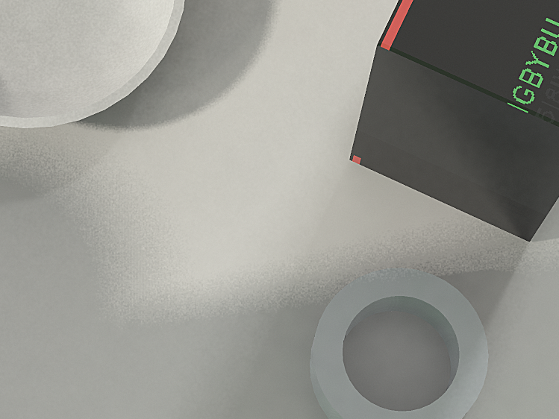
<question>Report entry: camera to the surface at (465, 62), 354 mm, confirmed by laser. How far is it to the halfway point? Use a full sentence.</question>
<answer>That would be 177 mm.</answer>
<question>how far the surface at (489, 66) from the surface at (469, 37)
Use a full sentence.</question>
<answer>The straight-line distance between the surface at (489, 66) and the surface at (469, 37) is 7 mm.</answer>
